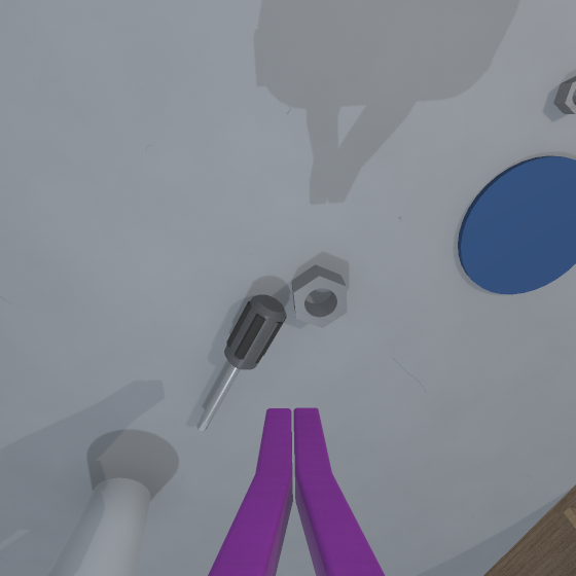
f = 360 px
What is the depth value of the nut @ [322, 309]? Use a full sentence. The range from the camera to the nut @ [322, 309] is 234 millimeters.
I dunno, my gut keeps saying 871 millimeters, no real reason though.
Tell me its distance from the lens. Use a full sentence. In camera coordinates, the nut @ [322, 309] has a depth of 234 millimeters.
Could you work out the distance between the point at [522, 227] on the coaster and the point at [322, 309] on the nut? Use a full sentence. The segment joining the point at [522, 227] on the coaster and the point at [322, 309] on the nut has a length of 132 millimeters.
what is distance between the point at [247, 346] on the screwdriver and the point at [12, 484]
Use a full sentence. As the crow flies, the point at [247, 346] on the screwdriver to the point at [12, 484] is 252 millimeters.
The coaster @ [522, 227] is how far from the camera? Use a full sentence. Relative to the camera, the coaster @ [522, 227] sits at a depth of 223 millimeters.
